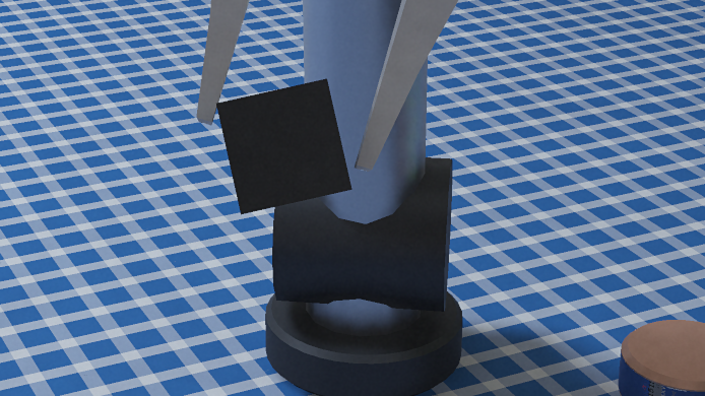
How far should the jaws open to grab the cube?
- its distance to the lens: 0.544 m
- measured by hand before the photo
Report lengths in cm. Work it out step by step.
Distance = 54.4 cm (given)
Edge pixels: (229, 158), (338, 134)
Apparent size = sqrt((338 - 229)**2 + (158 - 134)**2) = 112 px
Focal length ~ 1630 px
True size = distance * apparent size / focal length = 54.4 * 112 / 1630 = 3.7 cm
